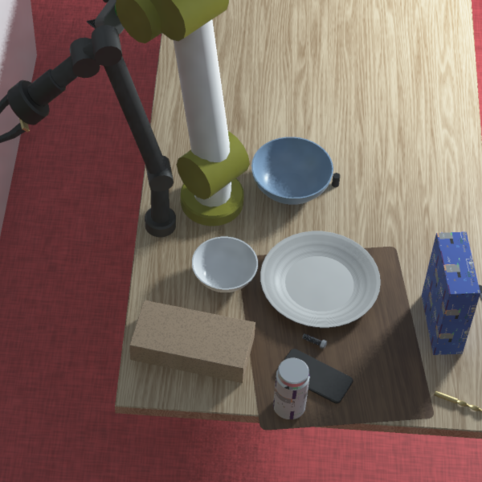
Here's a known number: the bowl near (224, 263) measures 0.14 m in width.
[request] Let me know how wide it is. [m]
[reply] No need to estimate: it's 0.14 m.
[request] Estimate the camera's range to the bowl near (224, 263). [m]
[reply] That's 2.98 m.
